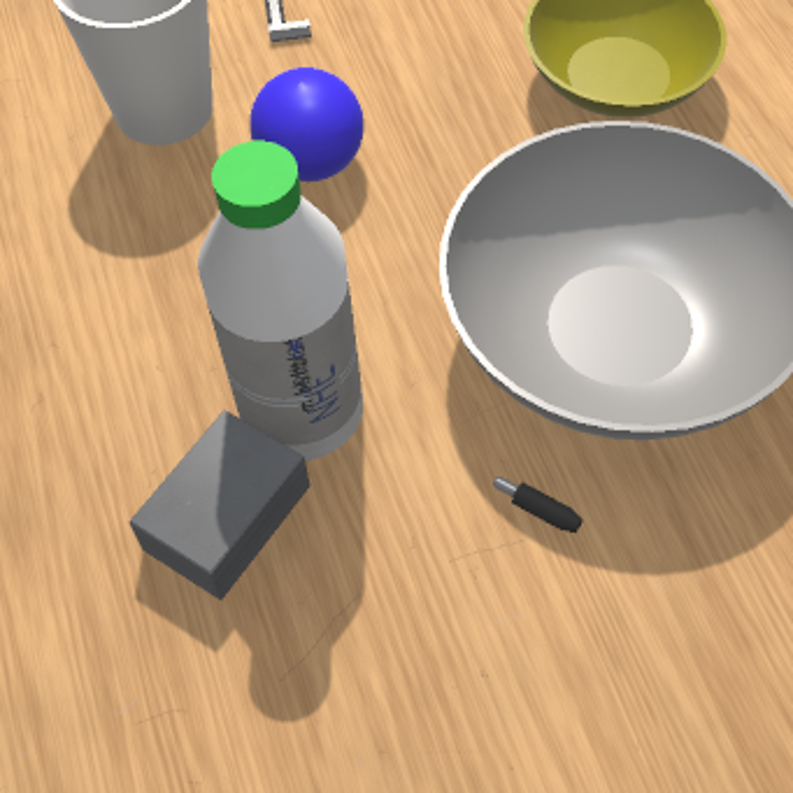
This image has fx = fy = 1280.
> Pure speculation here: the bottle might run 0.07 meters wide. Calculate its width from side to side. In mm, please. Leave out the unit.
52
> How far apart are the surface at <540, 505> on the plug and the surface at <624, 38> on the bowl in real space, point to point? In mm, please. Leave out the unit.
293
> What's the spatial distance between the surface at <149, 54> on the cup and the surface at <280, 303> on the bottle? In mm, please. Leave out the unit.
199
